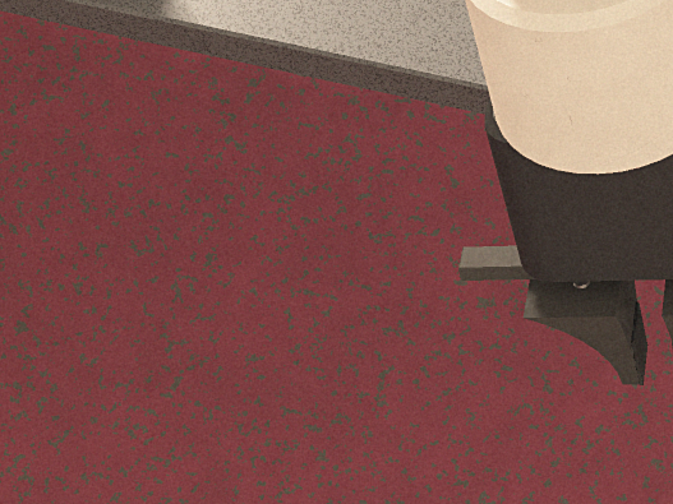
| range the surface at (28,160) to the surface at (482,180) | 0.474 metres |
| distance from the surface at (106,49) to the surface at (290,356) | 0.416 metres |
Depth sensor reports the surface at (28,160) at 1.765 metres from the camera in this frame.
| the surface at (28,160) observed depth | 1.765 metres |
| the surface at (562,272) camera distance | 0.482 metres |
